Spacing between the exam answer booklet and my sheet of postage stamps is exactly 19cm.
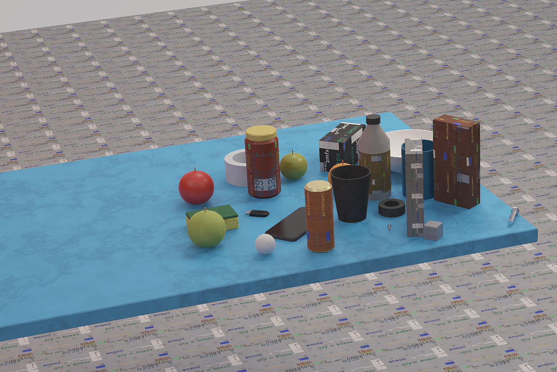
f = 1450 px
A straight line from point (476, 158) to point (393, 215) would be 21cm long.
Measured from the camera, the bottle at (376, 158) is 300cm away.
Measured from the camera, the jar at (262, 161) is 304cm away.
